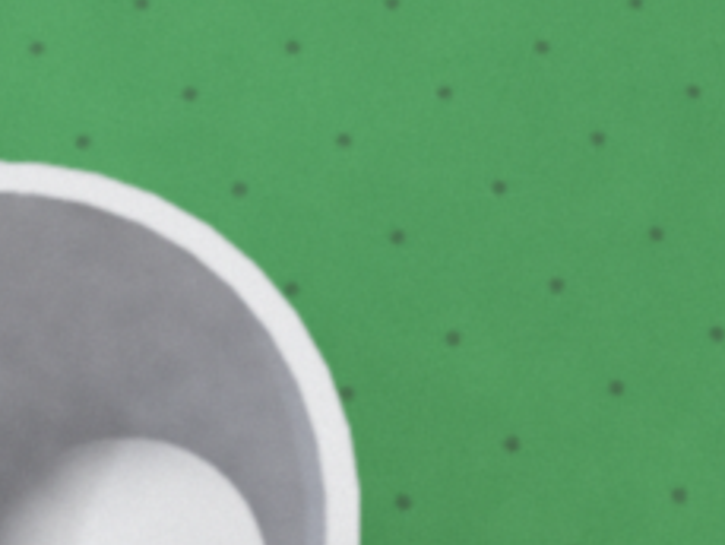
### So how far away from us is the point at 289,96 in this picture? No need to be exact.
24 cm

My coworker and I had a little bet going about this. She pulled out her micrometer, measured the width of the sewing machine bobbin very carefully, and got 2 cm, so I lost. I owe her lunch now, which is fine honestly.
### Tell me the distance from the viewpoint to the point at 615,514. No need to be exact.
22 cm

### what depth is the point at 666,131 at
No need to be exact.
24 cm

